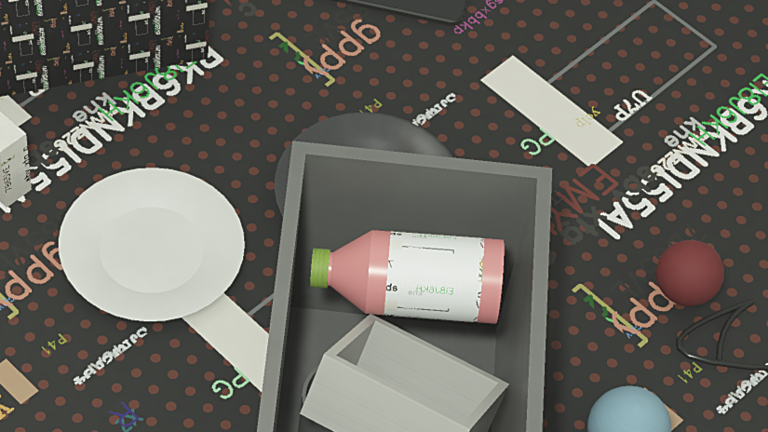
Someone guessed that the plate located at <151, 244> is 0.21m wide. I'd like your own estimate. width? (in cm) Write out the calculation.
Depth ≈ 173.4 cm
Opposite edges: (59, 244), (244, 244)
Size in pixels = 244 - 59 = 185 px
Focal length ≈ 1980 px
Physical size = depth · size in pixels / focal length = 173.4 · 185 / 1980 = 16.2 cm
